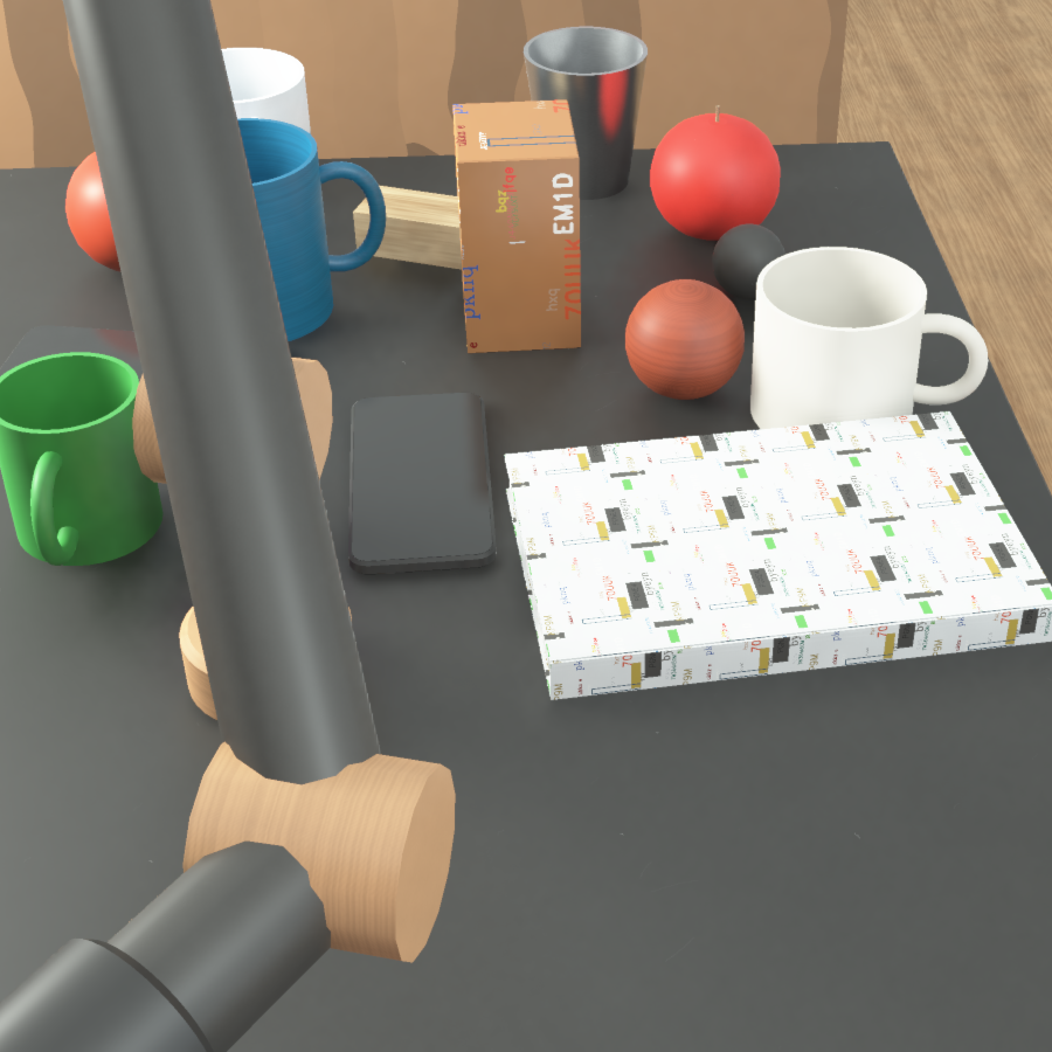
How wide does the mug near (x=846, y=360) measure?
About 11.2 centimetres
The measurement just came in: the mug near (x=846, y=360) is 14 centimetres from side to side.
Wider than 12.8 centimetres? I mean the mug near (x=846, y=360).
Yes
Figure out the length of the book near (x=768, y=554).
About 30.2 centimetres
